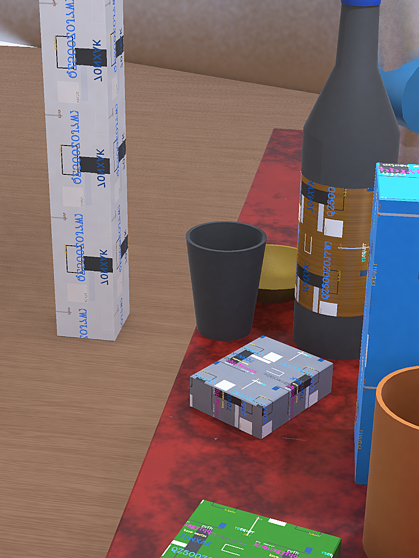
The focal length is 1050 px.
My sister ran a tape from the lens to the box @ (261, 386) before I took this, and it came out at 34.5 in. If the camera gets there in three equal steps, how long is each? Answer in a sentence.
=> That would be 11.5 in.
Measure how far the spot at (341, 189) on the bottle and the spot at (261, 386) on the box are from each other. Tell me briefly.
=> Straight line: 7.3 in.
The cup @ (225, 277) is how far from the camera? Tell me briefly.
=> Depth: 38.4 in.
